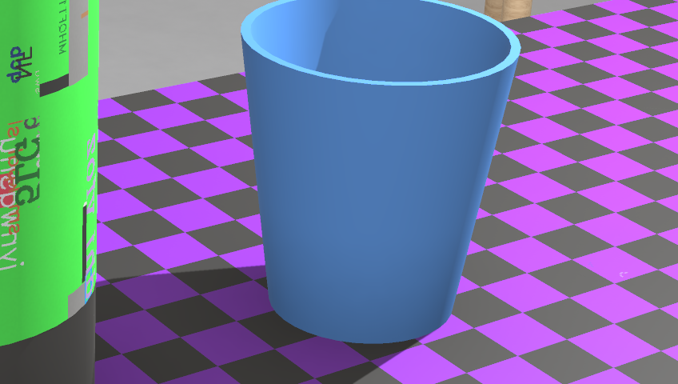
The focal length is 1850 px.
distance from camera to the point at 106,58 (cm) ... 260.3
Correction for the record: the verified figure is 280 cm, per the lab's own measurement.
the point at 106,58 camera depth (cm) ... 280
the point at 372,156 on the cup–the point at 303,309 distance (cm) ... 6.8
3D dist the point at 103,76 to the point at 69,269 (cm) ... 222.1
